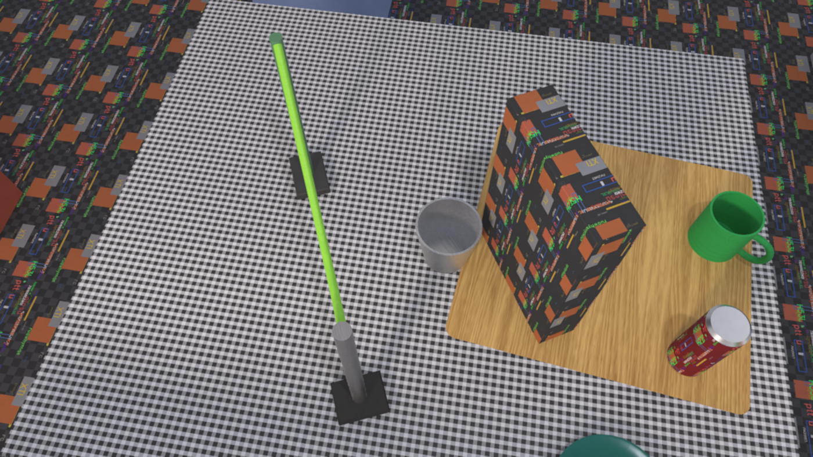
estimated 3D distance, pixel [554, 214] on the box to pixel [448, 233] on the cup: 28.3 cm
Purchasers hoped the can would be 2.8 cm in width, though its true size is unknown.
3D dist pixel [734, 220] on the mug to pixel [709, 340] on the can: 27.3 cm
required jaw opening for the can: 5.3 cm
